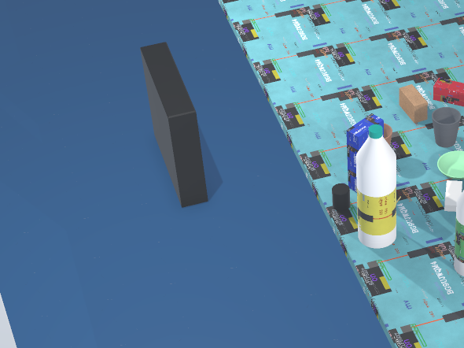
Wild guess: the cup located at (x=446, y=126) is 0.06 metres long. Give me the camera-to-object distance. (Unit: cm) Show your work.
True size ≈ 9.8 cm
Opposite edges: (446, 107), (446, 146)
Size in the image = 146 - 107 = 39 px
Focal length ≈ 1270 px
Depth = focal length · true size / size in the image = 1270 · 9.8 / 39 = 319.1 cm
